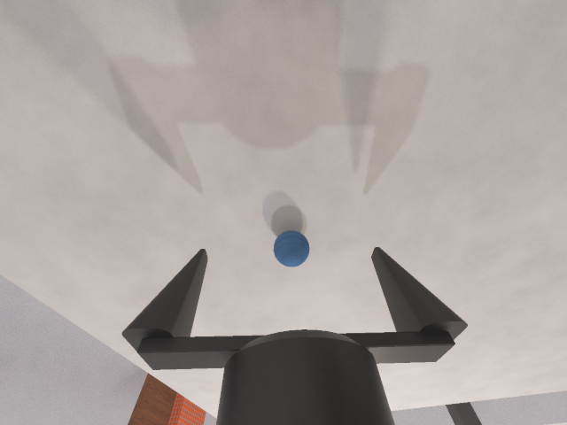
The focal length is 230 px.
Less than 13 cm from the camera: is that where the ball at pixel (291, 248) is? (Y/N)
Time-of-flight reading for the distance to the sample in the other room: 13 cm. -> N.
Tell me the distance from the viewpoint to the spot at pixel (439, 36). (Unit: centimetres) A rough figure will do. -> 11 cm.
